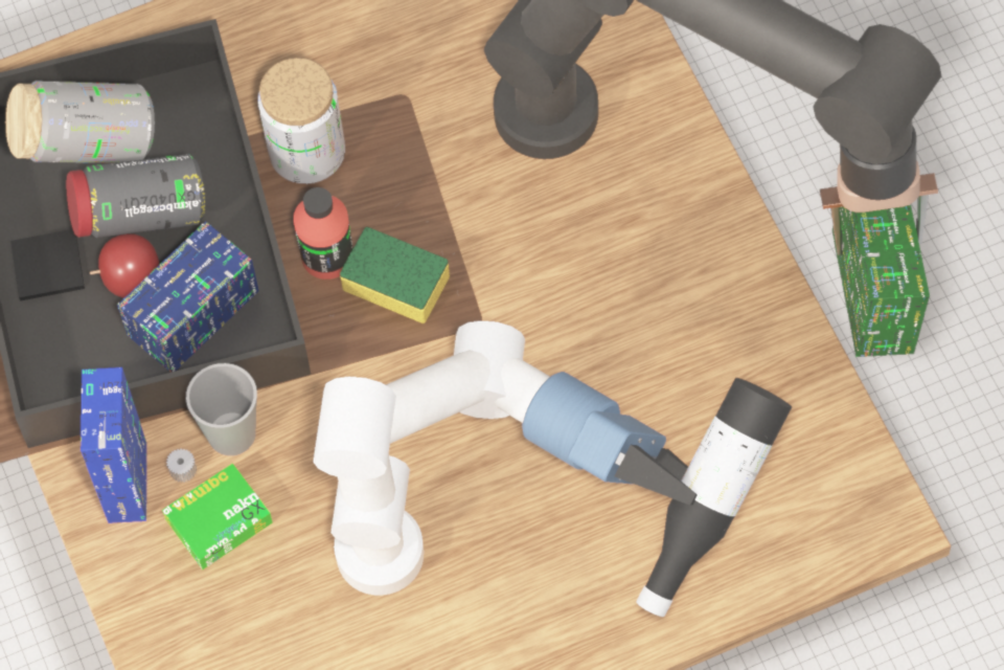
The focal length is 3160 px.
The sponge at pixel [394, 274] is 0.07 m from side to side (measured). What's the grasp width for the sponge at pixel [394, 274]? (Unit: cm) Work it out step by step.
Real span = 7.0 cm (given)
There's nothing to calculate: the width is 7.0 cm.
